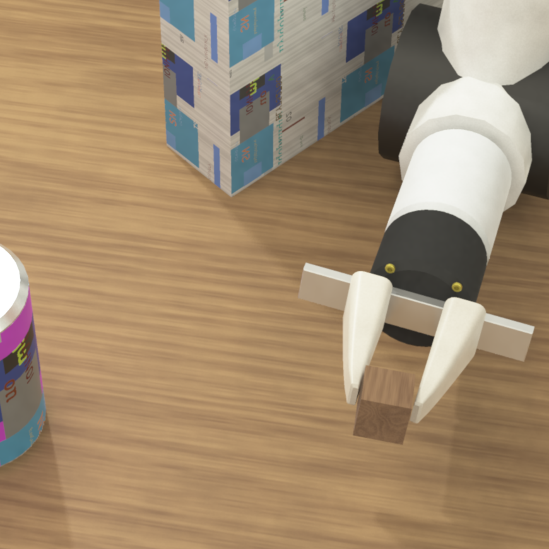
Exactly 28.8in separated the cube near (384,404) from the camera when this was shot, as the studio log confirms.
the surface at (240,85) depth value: 35in
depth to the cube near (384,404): 28.8in
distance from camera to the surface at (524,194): 37.1in
